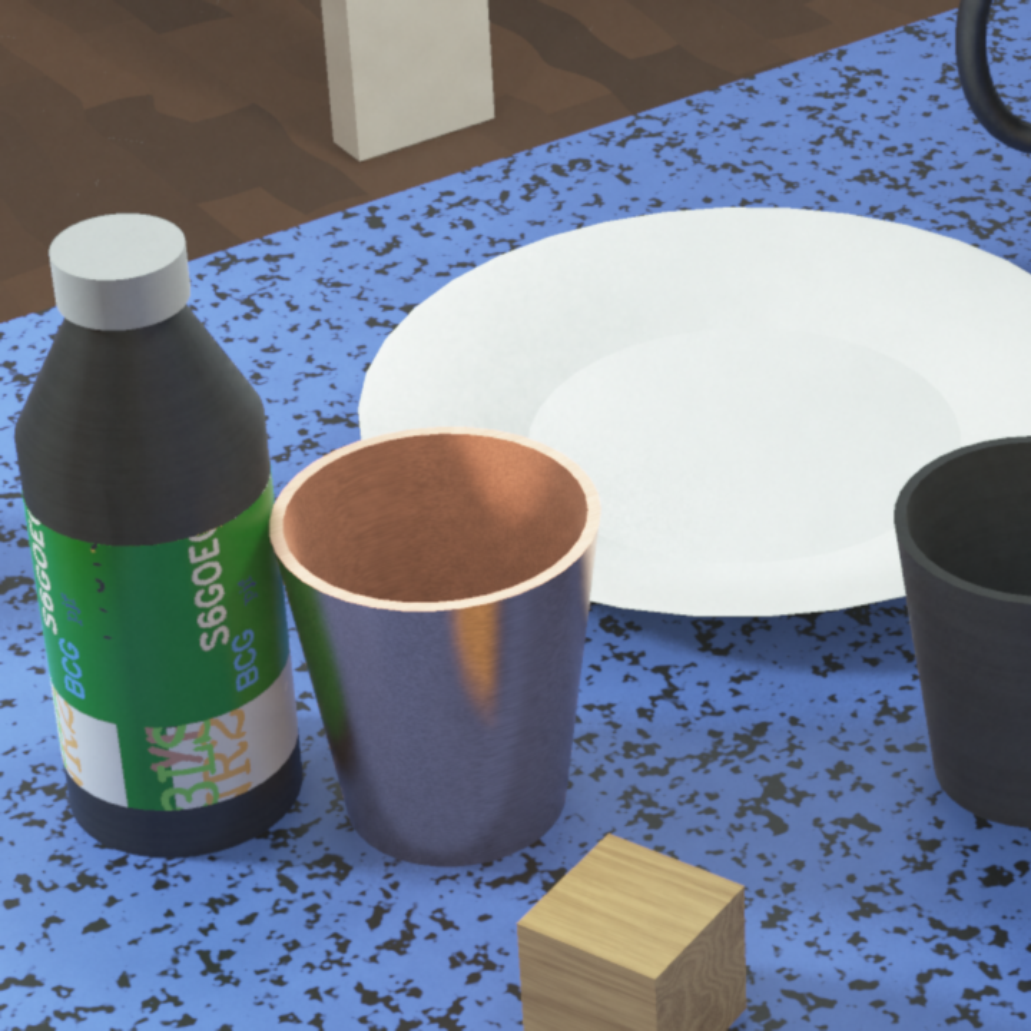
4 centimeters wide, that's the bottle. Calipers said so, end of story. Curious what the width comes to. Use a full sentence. The physical width of the bottle comes out to 4 centimeters.
